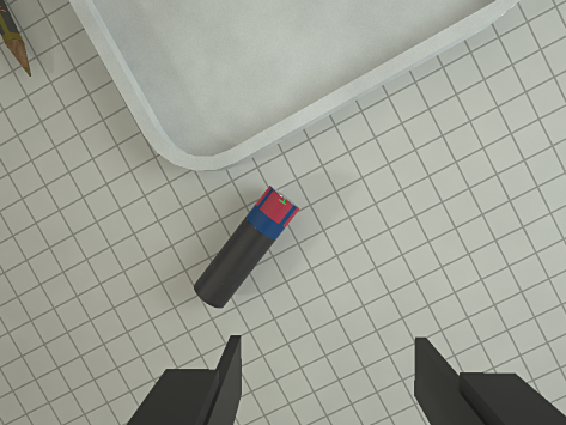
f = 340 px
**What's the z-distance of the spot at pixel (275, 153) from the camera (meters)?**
0.192 metres

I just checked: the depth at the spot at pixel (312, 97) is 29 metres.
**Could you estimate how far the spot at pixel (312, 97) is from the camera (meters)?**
Roughly 0.186 metres. The 29 metres figure must have the wrong number or unit.

